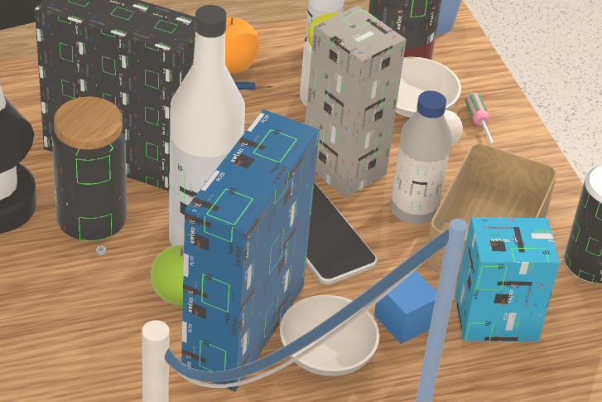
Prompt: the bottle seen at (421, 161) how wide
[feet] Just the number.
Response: 0.2

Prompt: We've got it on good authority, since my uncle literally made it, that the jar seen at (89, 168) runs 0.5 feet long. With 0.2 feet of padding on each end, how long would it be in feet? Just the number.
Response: 0.9

